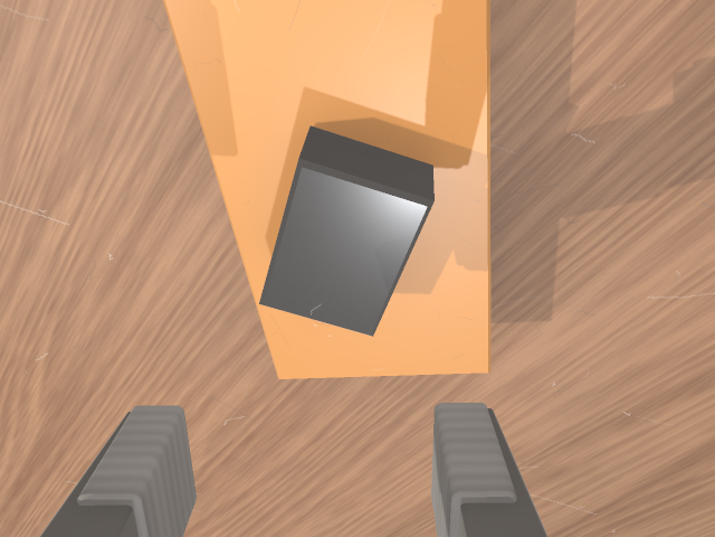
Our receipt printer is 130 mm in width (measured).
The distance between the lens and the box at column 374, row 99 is 133 mm.
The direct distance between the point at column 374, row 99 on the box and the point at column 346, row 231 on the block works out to 30 mm.
